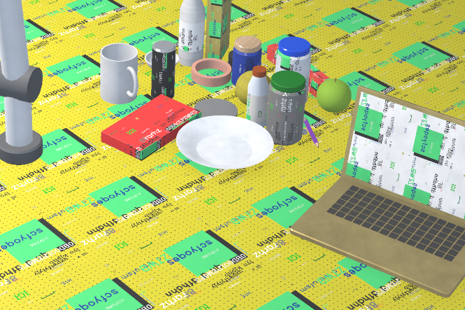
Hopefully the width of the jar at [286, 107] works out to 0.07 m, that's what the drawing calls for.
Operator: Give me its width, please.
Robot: Something like 0.08 m.
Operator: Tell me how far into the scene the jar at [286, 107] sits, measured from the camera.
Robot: Somewhere near 2.71 m.
